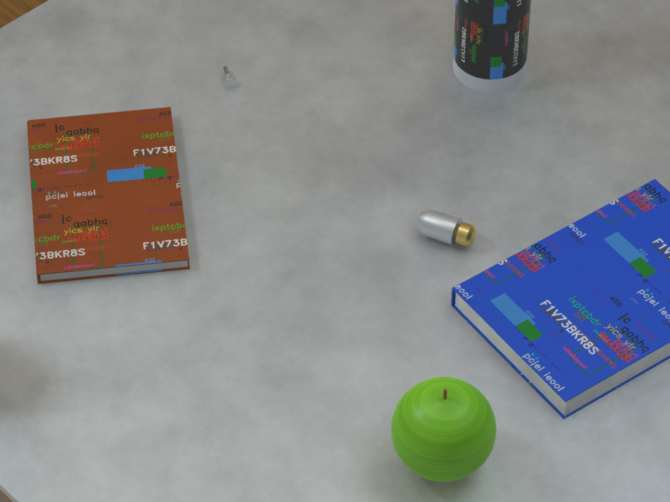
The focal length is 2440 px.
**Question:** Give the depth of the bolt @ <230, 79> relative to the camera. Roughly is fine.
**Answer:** 2.1 meters.

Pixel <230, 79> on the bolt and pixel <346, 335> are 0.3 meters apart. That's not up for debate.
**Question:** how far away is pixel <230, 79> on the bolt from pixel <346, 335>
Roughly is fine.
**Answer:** 0.3 meters.

